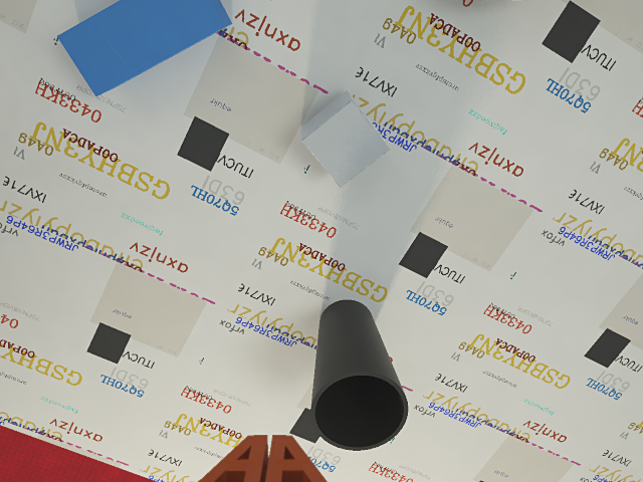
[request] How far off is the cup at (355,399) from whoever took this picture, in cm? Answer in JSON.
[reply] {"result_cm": 43.5}
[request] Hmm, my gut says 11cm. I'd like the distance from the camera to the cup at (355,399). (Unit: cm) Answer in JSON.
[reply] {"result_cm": 43.5}
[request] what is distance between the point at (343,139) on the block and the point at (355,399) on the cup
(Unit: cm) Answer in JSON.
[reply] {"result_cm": 19.5}
